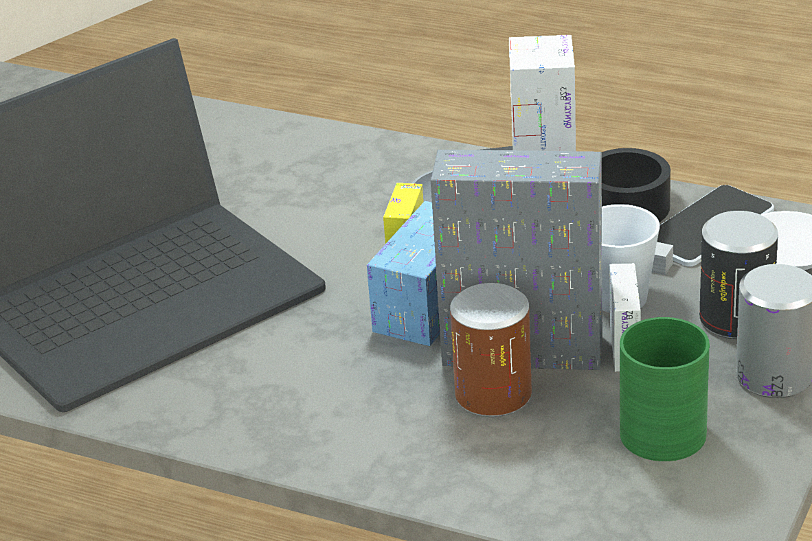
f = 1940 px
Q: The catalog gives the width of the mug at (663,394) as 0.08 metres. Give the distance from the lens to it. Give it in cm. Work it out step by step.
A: Physical size = 8.0 cm (given)
Edges: (619, 389), (707, 389)
Size in the image = 707 - 619 = 88 px
Depth = focal length · physical size / size in the image = 1940 · 8.0 / 88 = 176.4 cm
